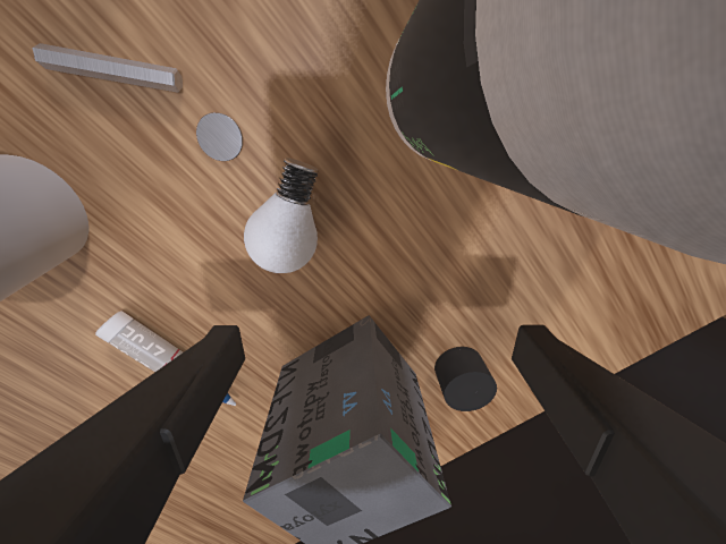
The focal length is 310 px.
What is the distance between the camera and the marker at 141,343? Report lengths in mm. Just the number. 185
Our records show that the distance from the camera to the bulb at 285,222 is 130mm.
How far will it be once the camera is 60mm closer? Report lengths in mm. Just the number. 70
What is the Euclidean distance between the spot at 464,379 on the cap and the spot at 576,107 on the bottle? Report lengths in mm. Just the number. 174
